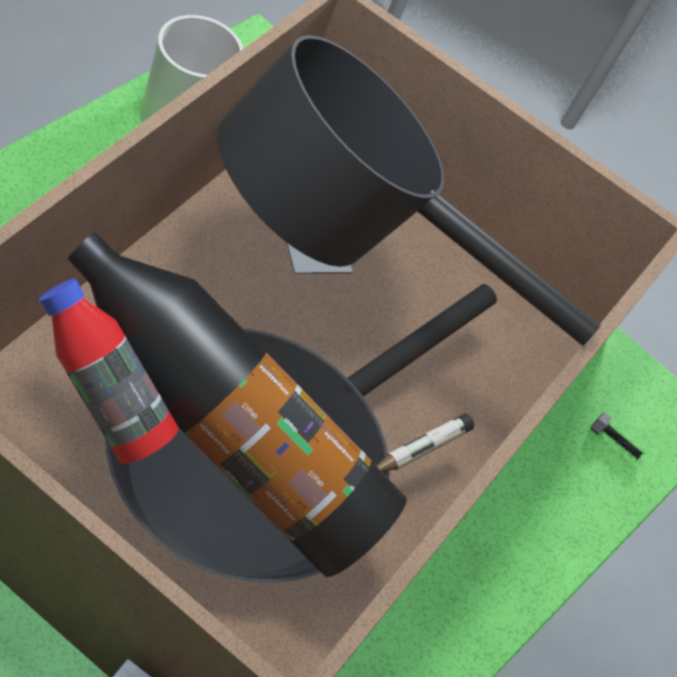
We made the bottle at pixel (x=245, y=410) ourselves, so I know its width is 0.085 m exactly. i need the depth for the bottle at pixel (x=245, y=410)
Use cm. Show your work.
Physical span: about 8.5 cm (as stated)
Edges: (186, 434), (268, 355)
Apparent span = sqrt((268 - 186)^2 + (434 - 355)^2) = 114 px
Focal length: about 1370 px
Distance from the camera = focal length * physical span / apparent span = 1370 * 8.5 / 114 = 102.1 cm
